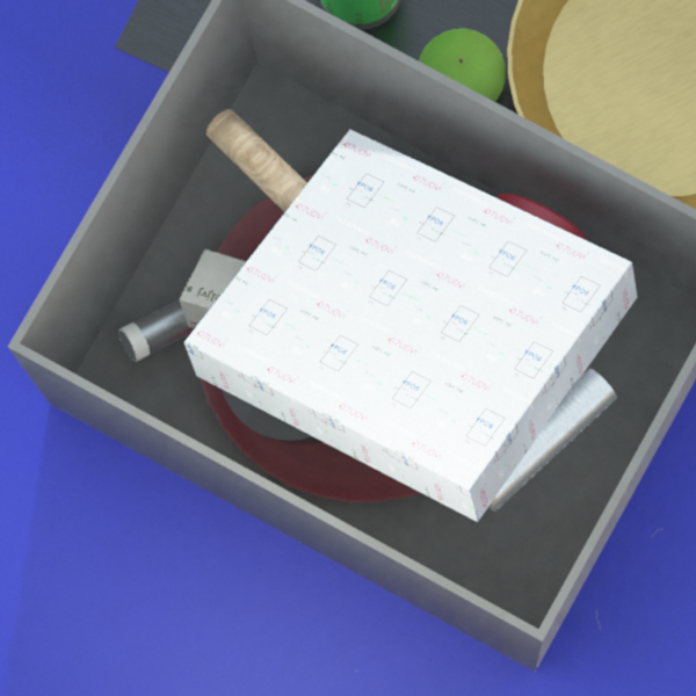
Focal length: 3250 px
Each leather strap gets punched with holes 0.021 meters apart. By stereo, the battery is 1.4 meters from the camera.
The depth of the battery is 1.4 meters.
